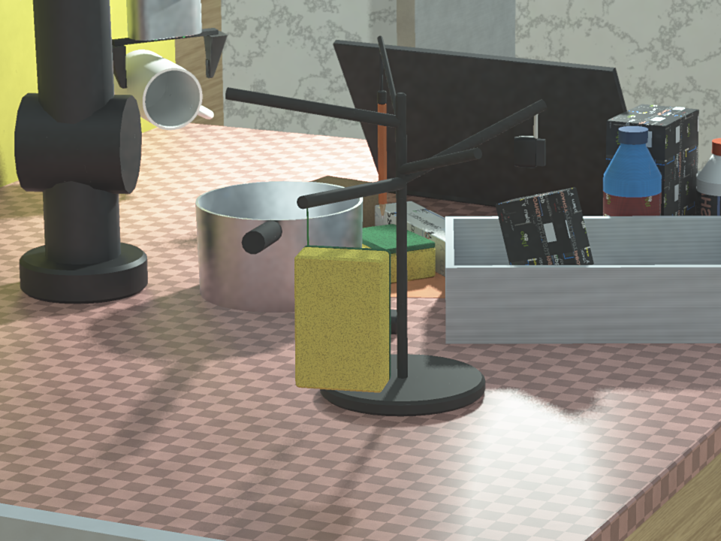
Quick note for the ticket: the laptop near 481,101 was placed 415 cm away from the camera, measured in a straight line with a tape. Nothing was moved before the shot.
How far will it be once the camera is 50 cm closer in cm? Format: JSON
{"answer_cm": 365}
